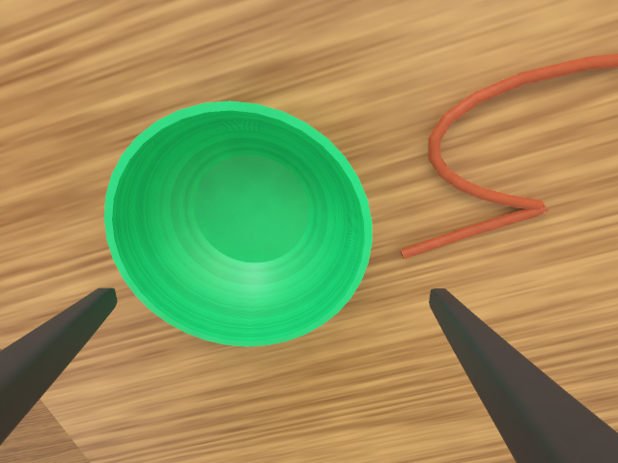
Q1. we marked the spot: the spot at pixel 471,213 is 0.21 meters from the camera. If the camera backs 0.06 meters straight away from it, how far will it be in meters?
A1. 0.27

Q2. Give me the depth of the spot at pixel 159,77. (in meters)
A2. 0.18

